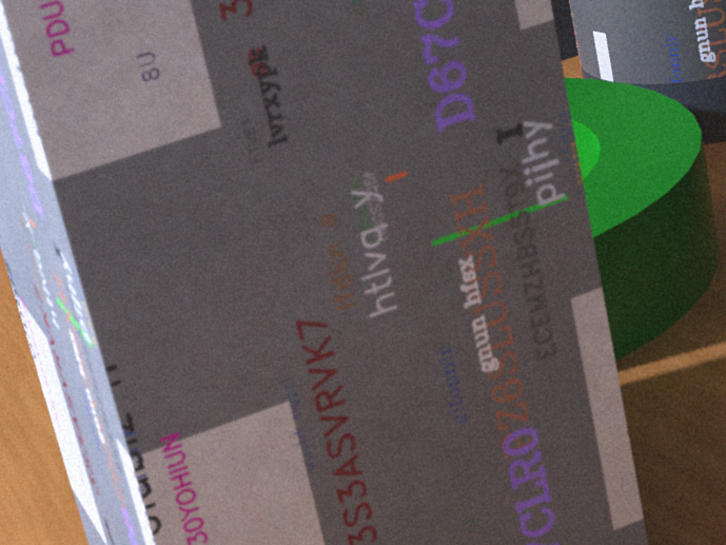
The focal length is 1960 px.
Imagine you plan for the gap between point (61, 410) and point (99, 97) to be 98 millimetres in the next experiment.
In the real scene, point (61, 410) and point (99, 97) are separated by 80 millimetres, point to point.
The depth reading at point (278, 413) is 243 millimetres.
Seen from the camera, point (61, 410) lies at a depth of 291 millimetres.
